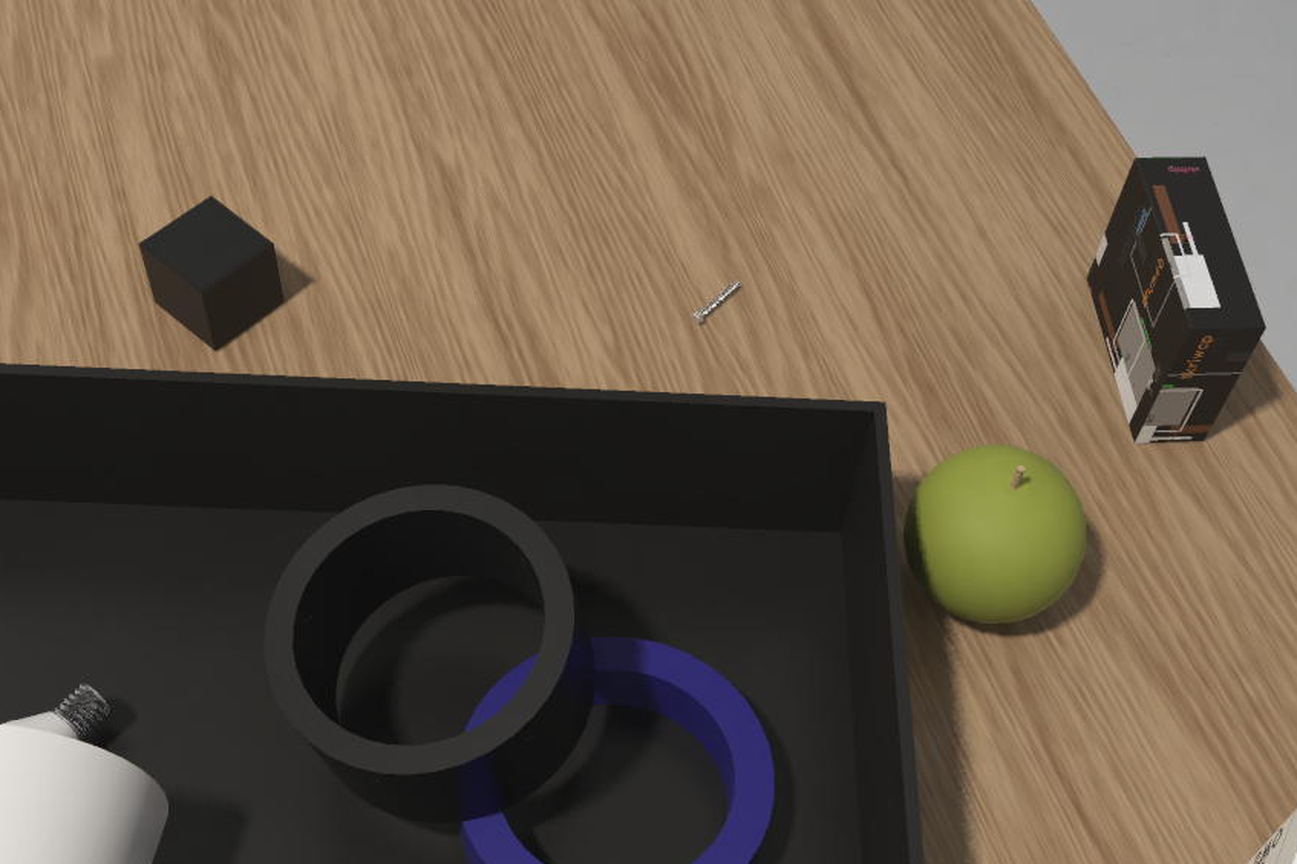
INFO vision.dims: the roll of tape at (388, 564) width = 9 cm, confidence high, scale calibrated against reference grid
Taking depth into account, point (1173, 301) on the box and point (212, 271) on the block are 34 cm apart.
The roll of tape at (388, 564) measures 9 cm across.
